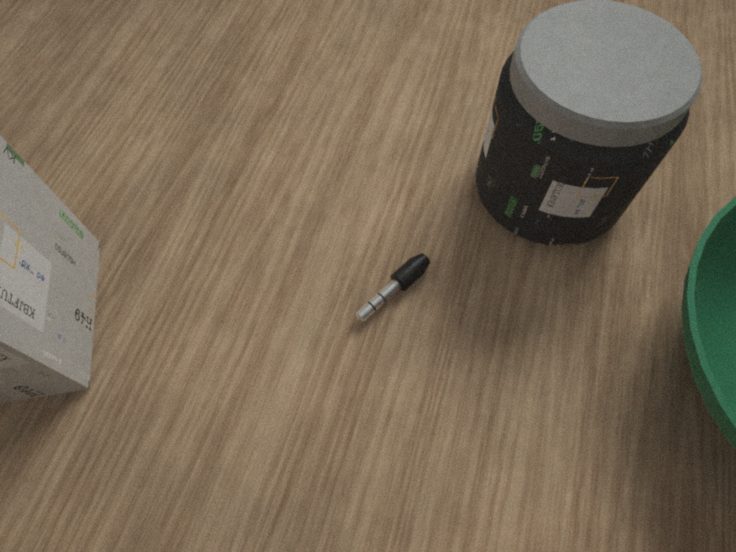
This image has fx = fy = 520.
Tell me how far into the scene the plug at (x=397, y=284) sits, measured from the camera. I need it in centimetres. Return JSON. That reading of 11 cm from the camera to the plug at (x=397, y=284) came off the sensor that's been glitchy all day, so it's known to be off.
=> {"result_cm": 28}
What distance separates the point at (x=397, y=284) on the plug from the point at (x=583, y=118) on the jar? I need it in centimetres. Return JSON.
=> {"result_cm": 12}
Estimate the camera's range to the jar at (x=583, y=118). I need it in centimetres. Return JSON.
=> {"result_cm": 22}
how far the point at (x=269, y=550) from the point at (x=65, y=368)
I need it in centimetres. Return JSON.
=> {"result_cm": 13}
